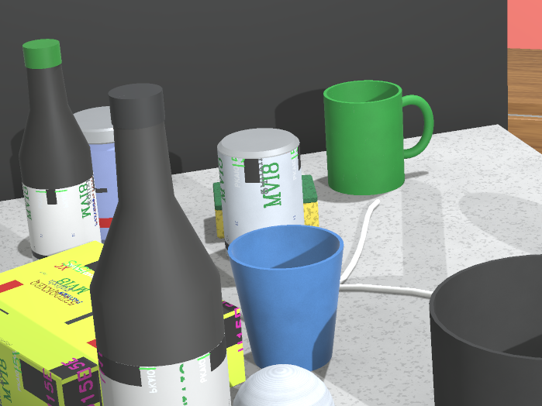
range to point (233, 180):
130.7 centimetres
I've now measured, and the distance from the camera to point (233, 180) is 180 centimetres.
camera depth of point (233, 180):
180 centimetres
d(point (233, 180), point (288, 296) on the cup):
31.7 centimetres
